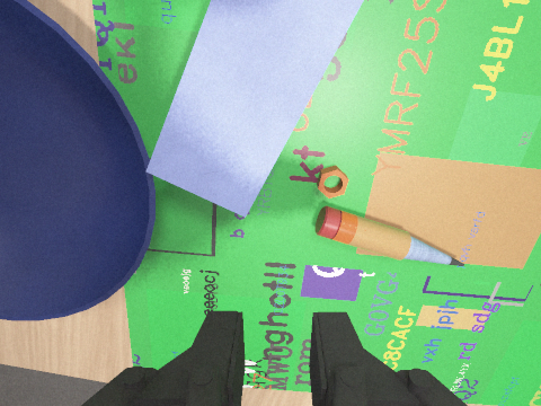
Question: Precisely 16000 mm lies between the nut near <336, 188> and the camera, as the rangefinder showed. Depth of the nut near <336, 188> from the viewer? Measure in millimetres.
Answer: Roughly 199 mm. The 16000 mm figure must have the wrong number or unit.

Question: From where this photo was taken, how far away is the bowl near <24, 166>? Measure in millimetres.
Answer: 198 mm.

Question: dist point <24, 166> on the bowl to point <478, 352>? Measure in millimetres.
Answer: 342 mm.

